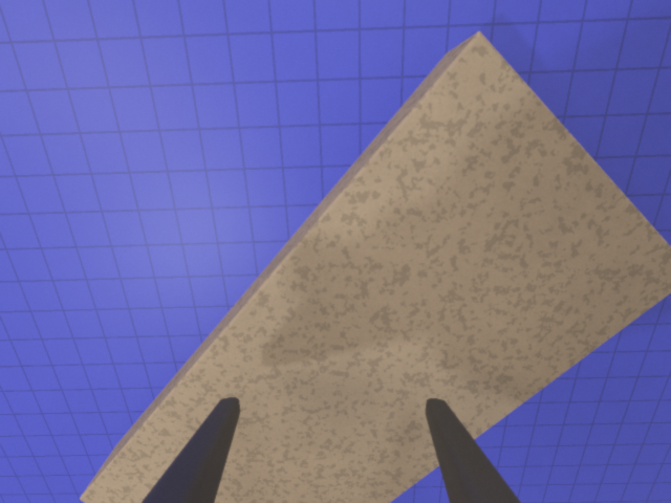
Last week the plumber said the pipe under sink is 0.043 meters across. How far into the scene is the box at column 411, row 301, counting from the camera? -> 0.098 meters
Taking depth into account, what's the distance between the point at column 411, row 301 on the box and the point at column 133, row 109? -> 0.103 meters
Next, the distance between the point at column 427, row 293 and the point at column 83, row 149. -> 0.117 meters
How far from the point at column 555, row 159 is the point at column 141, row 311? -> 0.144 meters
